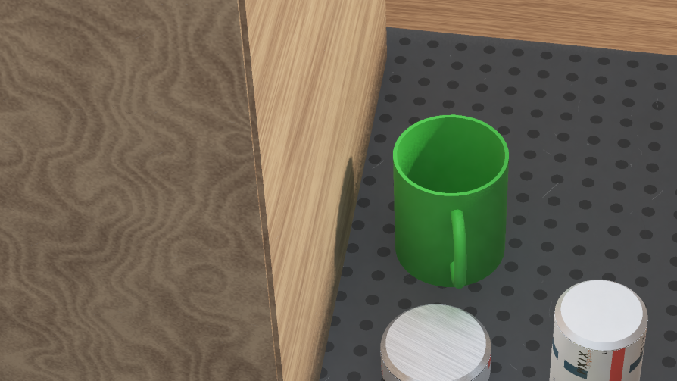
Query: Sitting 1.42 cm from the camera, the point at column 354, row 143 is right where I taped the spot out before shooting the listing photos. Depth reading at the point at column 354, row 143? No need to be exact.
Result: Roughly 1.42 m. The 1.42 cm figure must have the wrong number or unit.
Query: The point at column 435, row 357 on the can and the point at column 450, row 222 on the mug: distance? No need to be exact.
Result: They're about 0.11 m apart.
